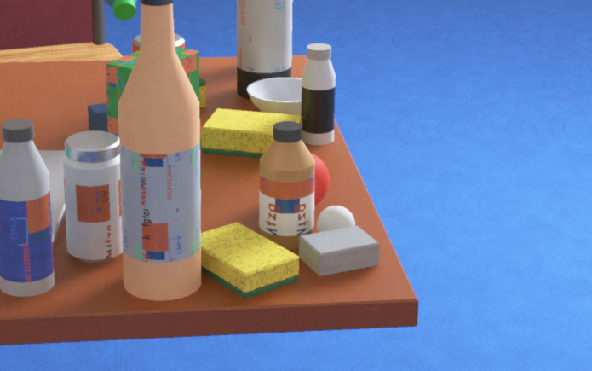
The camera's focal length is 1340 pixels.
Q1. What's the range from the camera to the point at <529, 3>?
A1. 520cm

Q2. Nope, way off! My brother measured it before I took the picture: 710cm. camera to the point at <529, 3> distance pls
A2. 710cm

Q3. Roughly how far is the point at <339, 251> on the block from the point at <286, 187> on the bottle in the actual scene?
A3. 12cm

